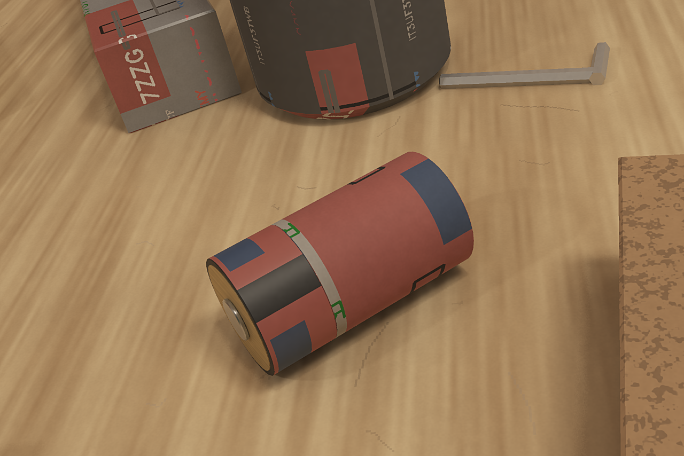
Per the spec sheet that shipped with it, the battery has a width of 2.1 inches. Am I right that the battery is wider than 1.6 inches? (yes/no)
yes

